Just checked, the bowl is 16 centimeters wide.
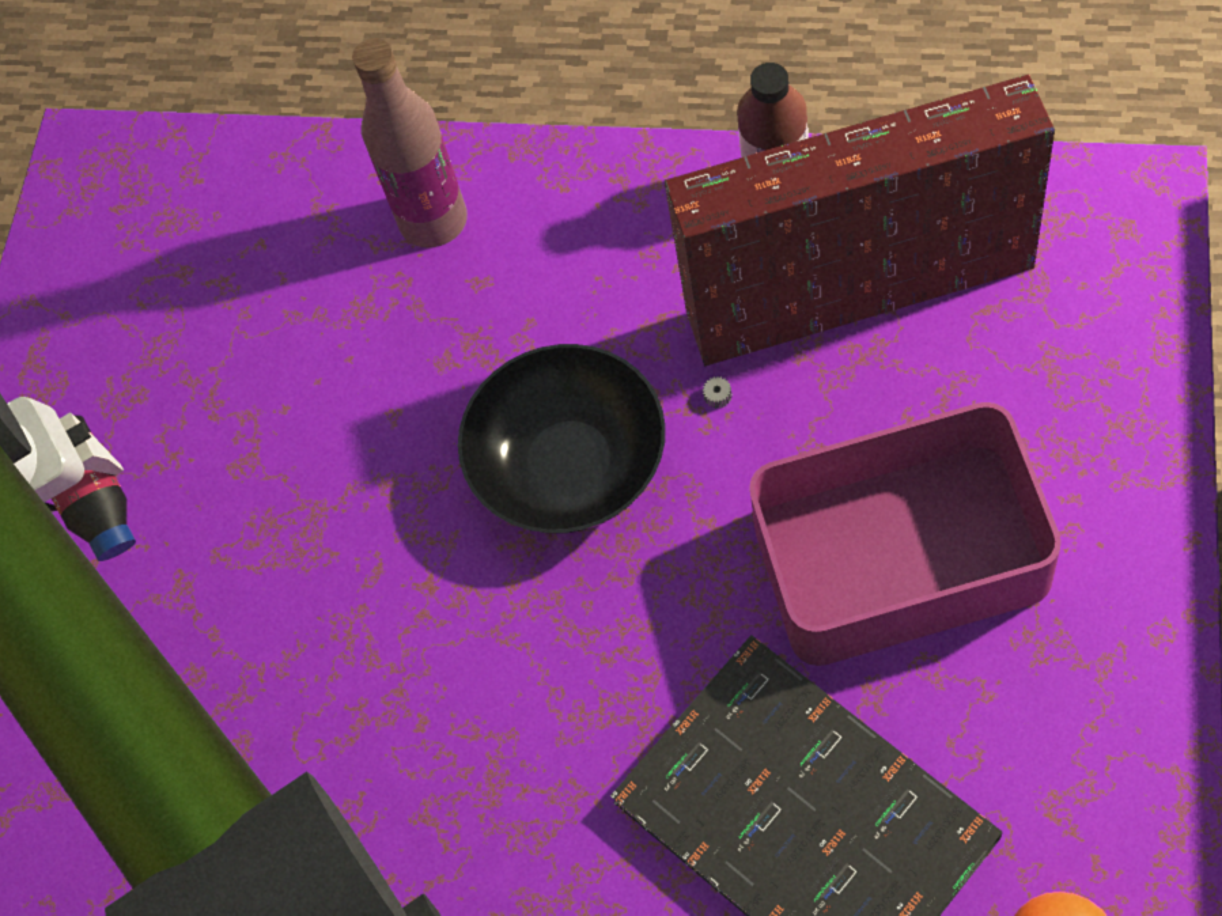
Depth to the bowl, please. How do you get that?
Real size ≈ 16.0 cm (from the question)
Edge pixels: (489, 511), (632, 367)
Size in pixels = sqrt((632 - 489)^2 + (511 - 367)^2) = 203 px
Focal length ≈ 1960 px
Distance = focal length * real size / size in pixels = 1960 * 16.0 / 203 = 154.5 cm
